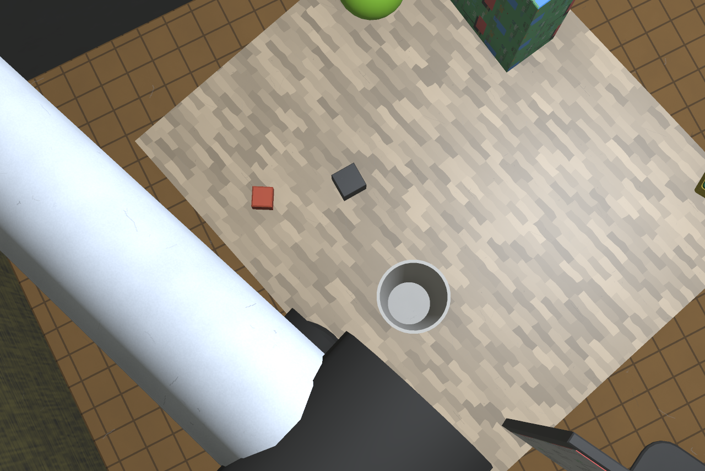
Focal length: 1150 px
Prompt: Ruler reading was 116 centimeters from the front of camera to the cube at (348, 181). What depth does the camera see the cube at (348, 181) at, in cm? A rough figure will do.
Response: 116 centimeters

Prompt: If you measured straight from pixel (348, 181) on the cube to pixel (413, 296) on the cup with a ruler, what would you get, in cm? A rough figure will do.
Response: 13 centimeters

